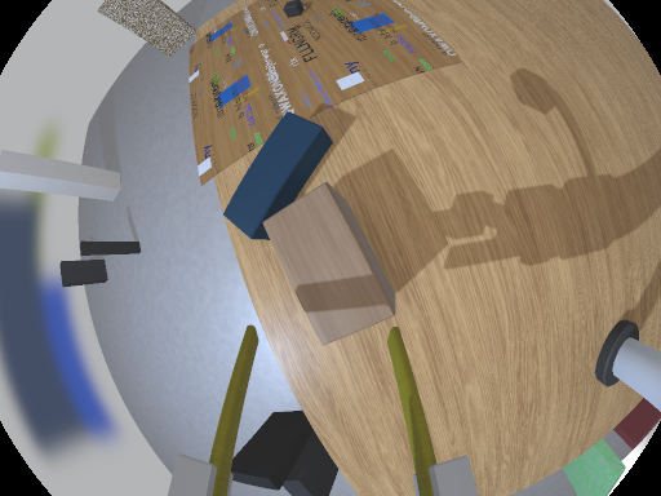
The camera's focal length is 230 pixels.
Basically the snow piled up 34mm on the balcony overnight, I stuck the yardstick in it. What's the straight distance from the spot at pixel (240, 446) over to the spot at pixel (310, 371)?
2066mm

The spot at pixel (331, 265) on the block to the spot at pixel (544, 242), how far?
206mm

